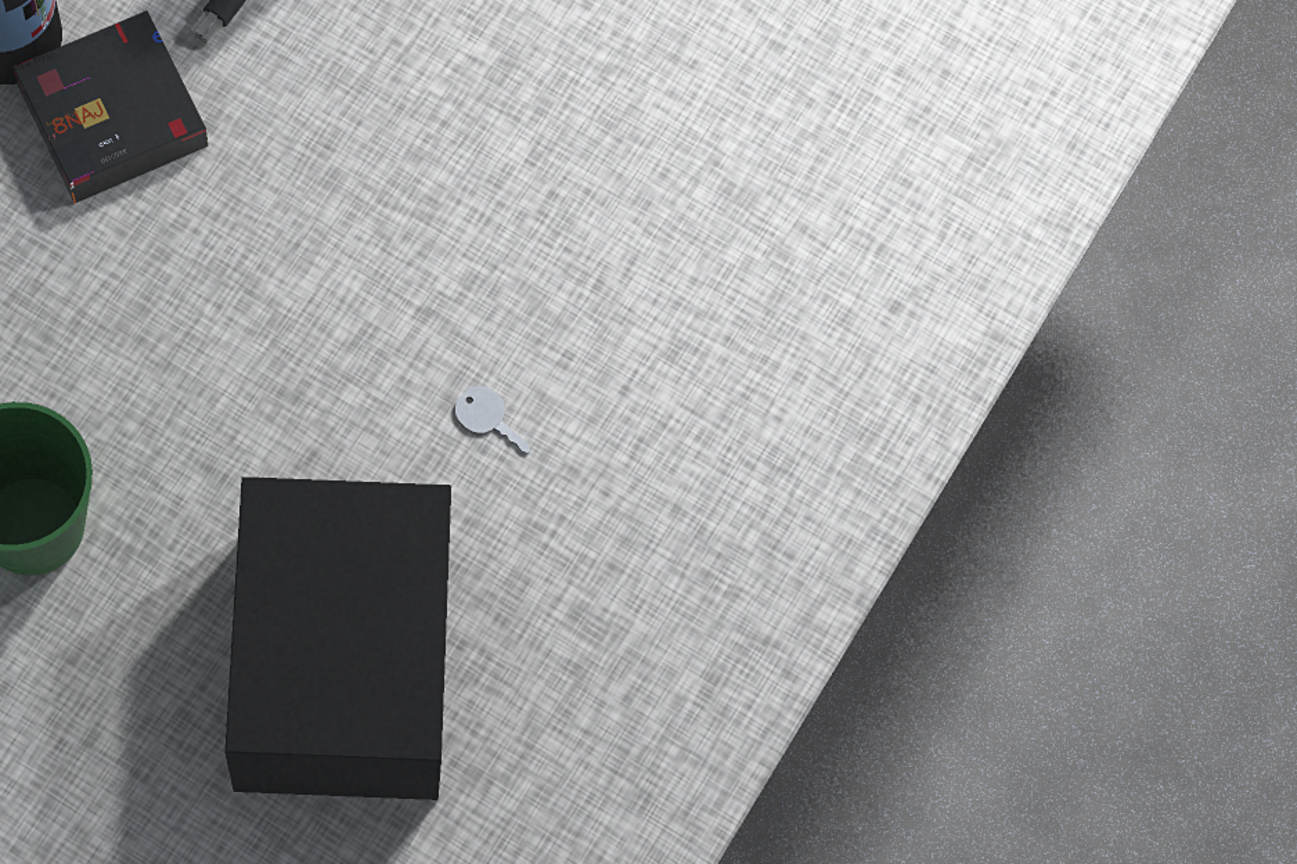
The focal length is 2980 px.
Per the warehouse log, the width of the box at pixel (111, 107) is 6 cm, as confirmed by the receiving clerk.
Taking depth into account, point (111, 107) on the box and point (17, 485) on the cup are 16 cm apart.
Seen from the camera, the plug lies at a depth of 120 cm.
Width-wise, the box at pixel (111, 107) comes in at 6 cm.
